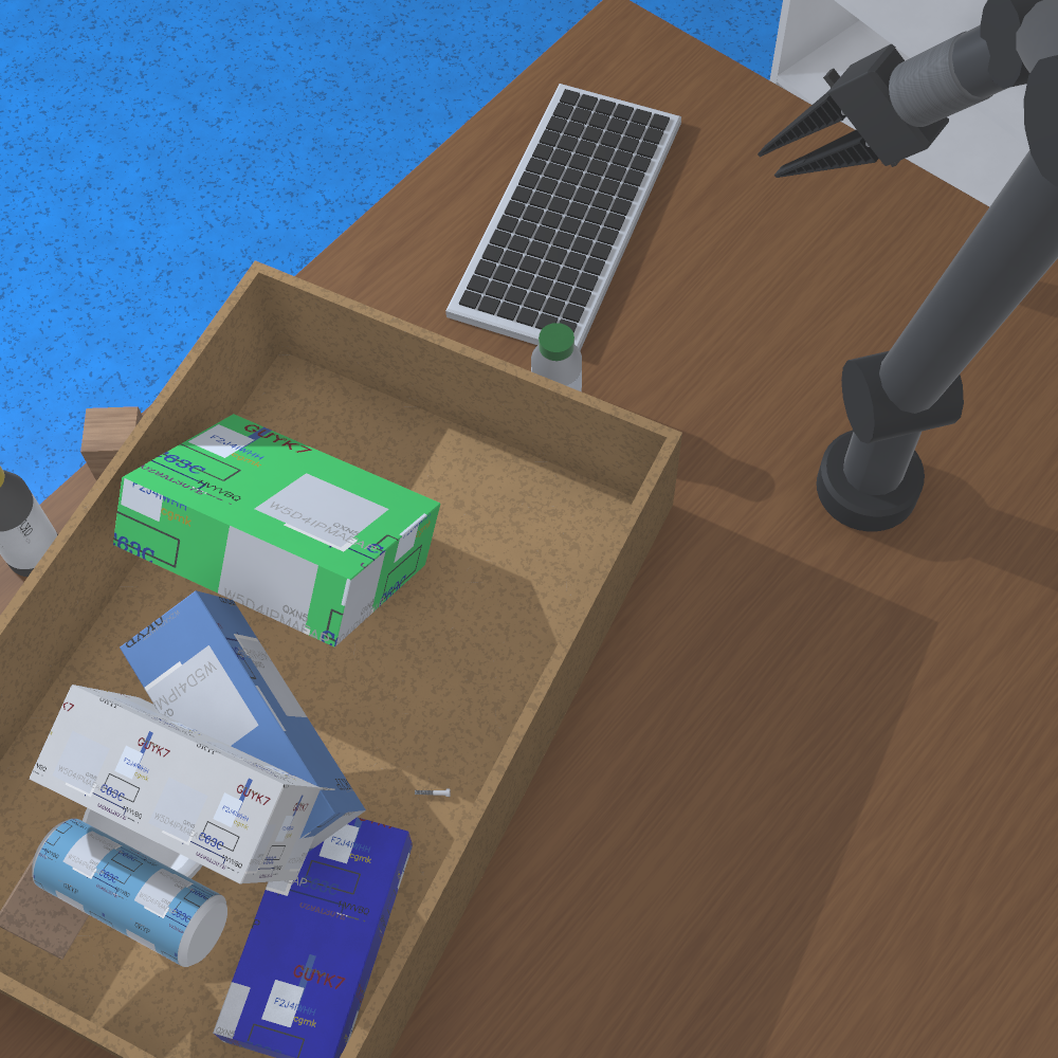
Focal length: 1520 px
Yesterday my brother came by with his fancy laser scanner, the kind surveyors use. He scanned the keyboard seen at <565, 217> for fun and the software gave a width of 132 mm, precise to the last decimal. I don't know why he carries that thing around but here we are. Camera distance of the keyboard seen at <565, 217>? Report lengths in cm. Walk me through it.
Real size = 13.2 cm, as given
Endpoints: (506, 191), (627, 245)
Size in pixels = √((627 - 506)² + (245 - 191)²) = 133 px
Distance from the camera = focal length × real size / size in pixels = 1520 × 13.2 / 133 = 150.9 cm
